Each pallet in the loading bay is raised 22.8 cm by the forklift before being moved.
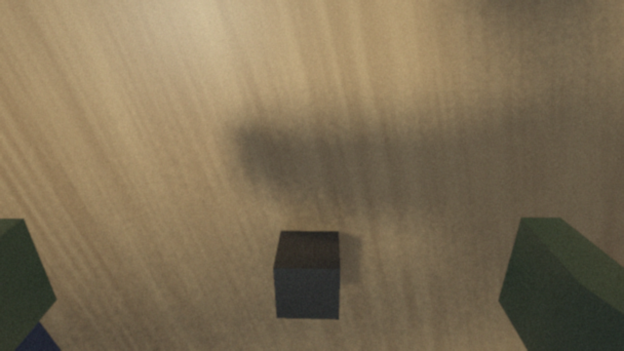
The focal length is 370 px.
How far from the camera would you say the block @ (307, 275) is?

About 15.3 cm.

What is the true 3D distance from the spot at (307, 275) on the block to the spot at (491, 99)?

About 10.2 cm.

